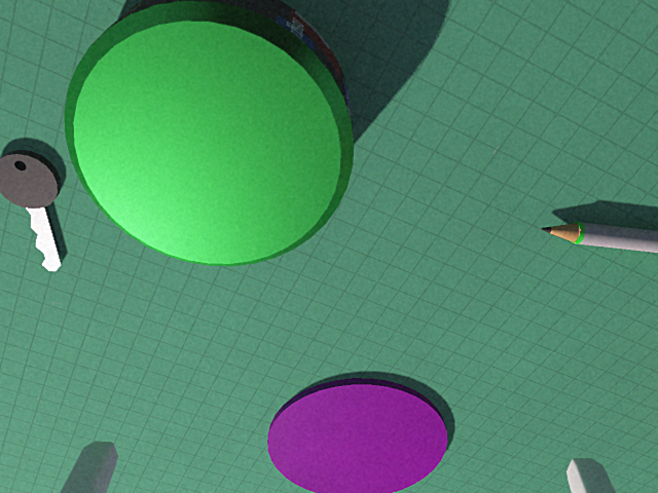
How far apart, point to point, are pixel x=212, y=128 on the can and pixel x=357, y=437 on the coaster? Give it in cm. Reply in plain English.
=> About 18.7 cm apart.
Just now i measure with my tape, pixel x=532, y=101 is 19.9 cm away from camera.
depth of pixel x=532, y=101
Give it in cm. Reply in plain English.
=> That's 19.9 cm.
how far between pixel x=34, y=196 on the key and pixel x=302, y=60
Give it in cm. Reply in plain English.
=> 12 cm
